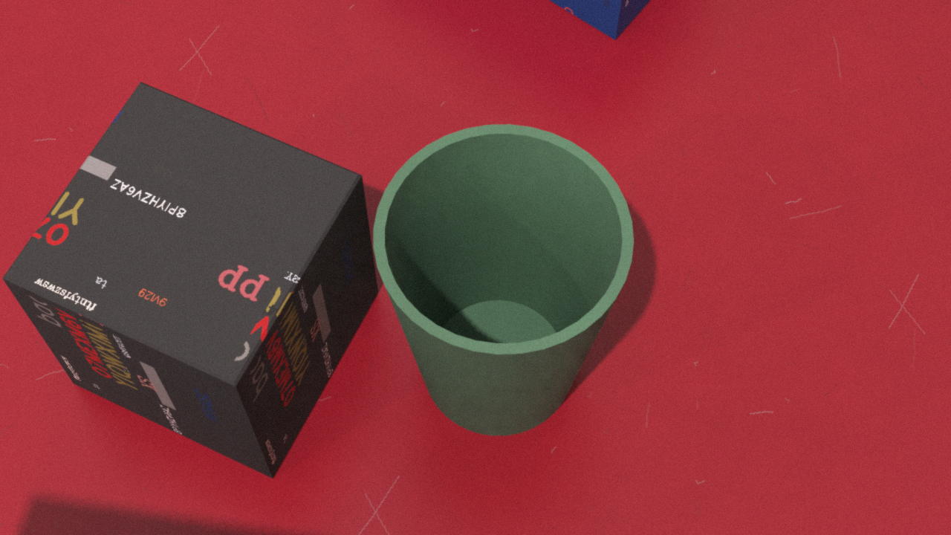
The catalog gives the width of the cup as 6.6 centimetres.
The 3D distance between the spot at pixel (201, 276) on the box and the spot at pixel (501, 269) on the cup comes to 10.2 centimetres.
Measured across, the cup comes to 6.6 centimetres.
